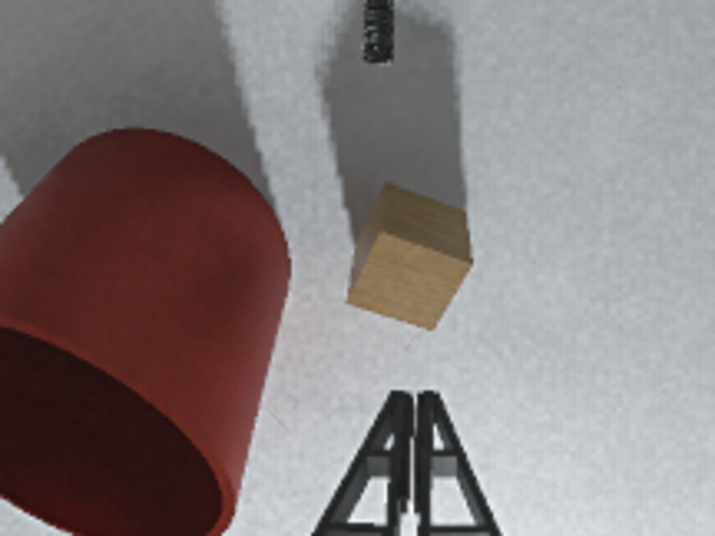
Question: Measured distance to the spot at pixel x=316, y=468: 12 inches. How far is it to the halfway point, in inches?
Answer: 6 inches

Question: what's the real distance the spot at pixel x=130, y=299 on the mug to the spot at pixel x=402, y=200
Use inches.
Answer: 3.6 inches

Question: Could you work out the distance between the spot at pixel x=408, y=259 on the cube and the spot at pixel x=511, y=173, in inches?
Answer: 1.8 inches

